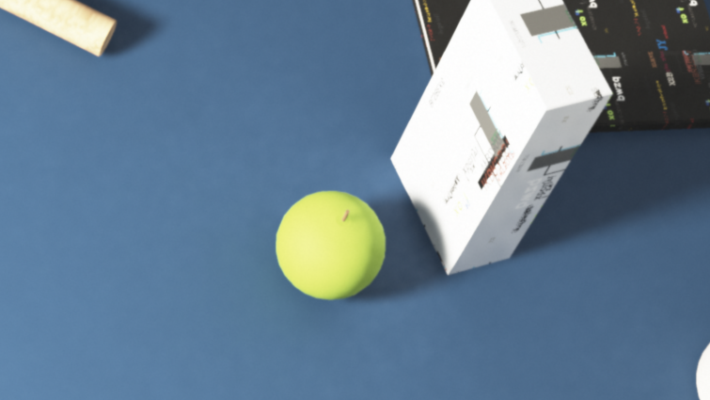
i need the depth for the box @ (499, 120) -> approximately 4.4 ft
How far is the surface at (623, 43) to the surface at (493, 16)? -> approximately 0.9 ft
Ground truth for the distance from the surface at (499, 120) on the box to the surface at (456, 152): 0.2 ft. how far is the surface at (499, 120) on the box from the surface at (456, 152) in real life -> 0.2 ft
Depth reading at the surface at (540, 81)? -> approximately 4.1 ft
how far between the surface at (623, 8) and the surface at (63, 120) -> approximately 1.3 ft
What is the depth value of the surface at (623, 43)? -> approximately 4.9 ft
